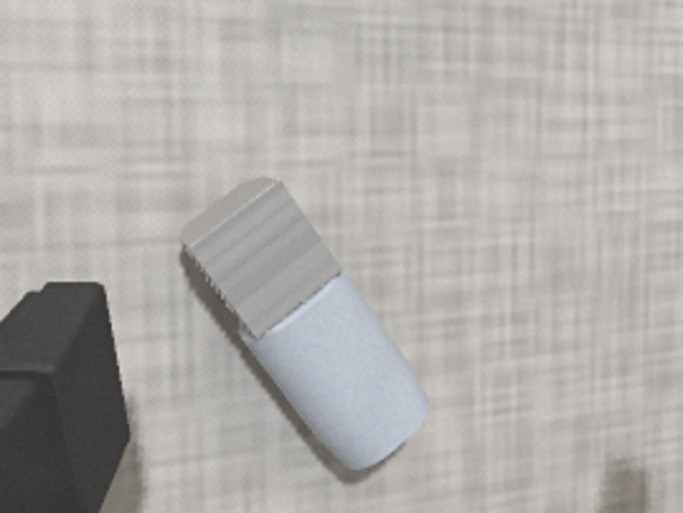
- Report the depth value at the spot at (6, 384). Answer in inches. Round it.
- 4 inches.
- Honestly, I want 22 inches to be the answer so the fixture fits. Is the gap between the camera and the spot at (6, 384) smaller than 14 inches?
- Yes.
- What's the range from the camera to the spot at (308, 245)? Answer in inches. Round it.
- 6 inches.
